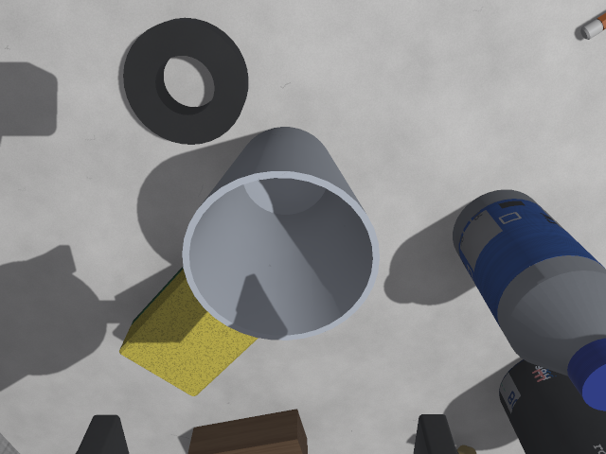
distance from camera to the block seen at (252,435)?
39.8 cm
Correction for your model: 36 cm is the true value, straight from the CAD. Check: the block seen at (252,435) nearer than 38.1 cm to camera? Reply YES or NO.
YES
